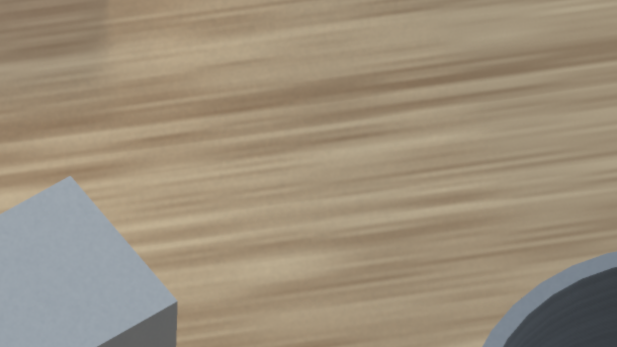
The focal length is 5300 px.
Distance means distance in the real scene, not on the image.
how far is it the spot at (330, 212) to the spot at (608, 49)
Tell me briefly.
Looks like 6.5cm.

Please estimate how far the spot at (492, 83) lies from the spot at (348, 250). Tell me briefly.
My estimate is 4.7cm.

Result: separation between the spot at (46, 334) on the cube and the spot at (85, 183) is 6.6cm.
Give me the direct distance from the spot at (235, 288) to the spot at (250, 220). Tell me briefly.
Straight line: 1.6cm.

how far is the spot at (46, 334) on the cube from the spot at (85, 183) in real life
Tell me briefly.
It's 6.6cm.

